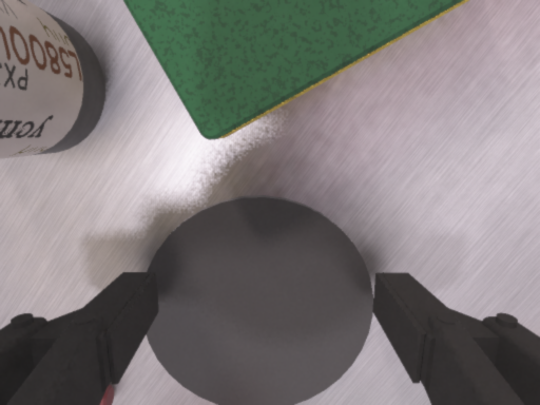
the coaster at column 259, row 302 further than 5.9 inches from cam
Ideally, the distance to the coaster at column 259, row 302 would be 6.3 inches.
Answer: Nope.
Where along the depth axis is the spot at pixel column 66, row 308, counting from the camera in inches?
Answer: ~5.2 inches.
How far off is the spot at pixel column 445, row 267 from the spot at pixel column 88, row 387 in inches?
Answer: ~4.8 inches.
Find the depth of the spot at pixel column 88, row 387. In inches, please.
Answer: ~3 inches.
